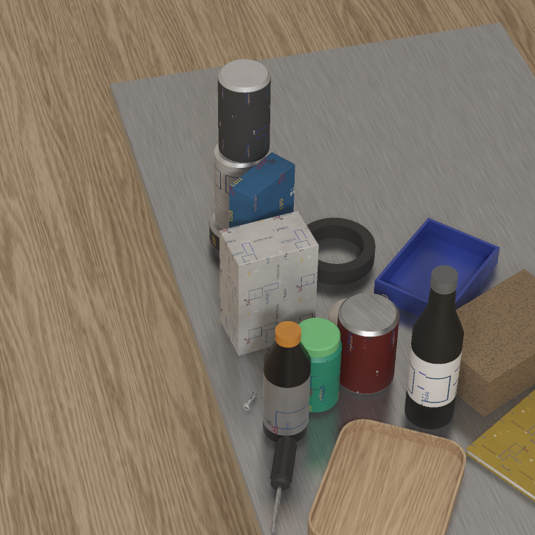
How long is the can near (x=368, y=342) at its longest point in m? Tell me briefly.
The longest visible dimension of the can near (x=368, y=342) is 0.13 m.
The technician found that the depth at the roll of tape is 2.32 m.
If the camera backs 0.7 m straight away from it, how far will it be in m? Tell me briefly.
That would be 3.02 m.
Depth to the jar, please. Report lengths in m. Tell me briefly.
The jar is at a depth of 2.04 m.
